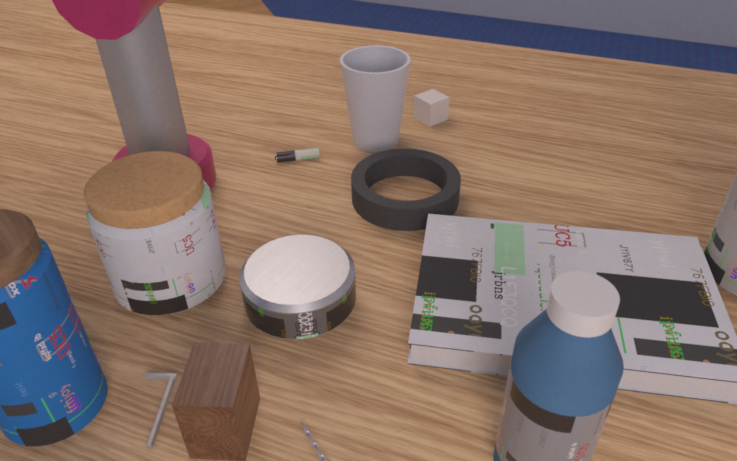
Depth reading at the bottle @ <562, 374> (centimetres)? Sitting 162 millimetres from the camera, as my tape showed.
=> 16.2 centimetres
